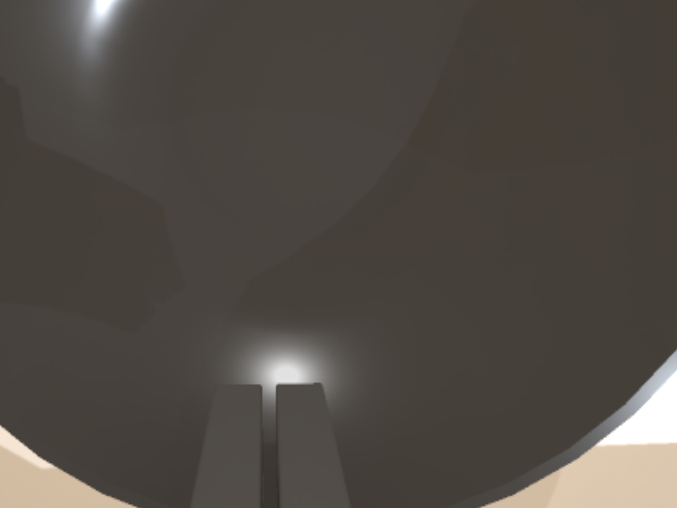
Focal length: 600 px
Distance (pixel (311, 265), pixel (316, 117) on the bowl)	3.8cm
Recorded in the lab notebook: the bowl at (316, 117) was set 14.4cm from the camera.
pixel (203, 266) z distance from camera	15.1cm
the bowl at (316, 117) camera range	14.4cm
